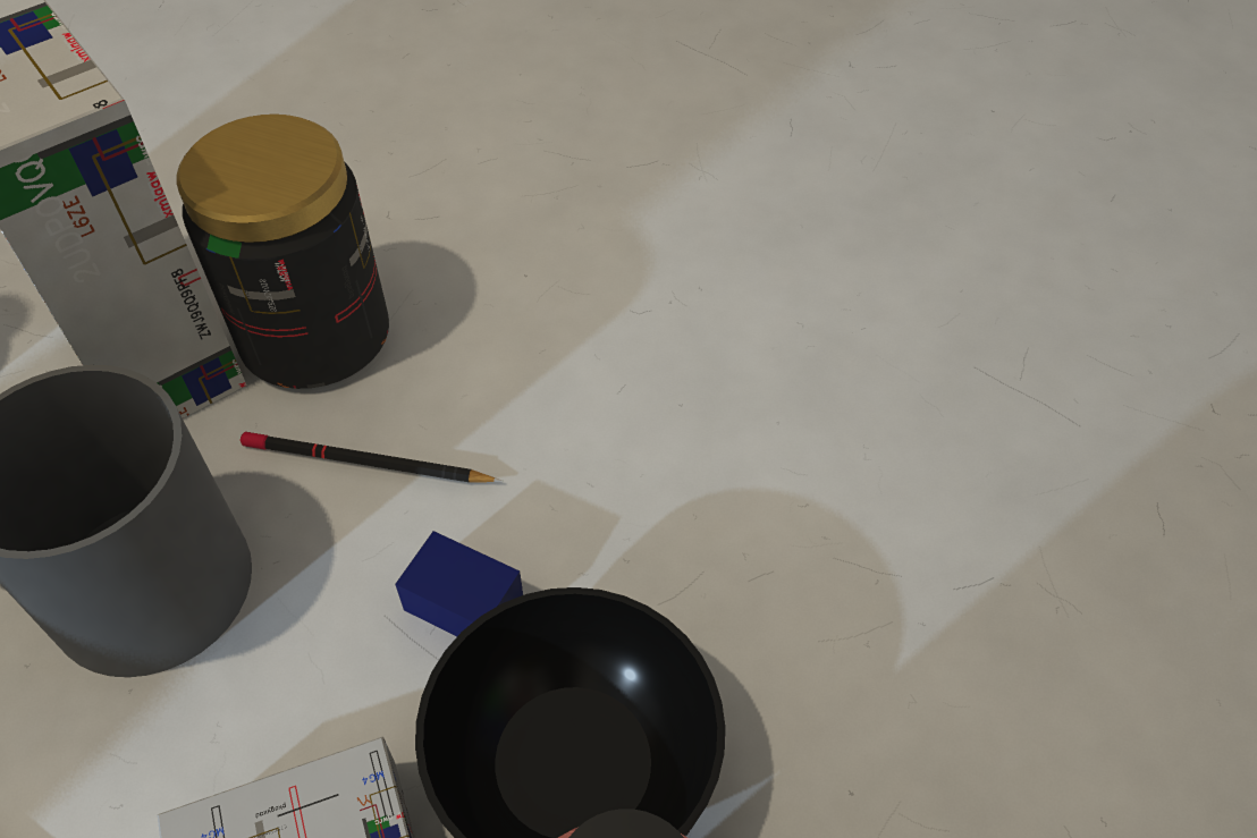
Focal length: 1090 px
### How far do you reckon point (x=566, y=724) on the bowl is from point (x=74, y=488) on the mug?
Approximately 9.4 in.

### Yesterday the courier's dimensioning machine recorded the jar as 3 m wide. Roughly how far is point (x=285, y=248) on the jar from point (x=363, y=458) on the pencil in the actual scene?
Just about 4.1 in.

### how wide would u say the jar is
I think there's been a mix-up: it looks like 3 in, not 3 m.

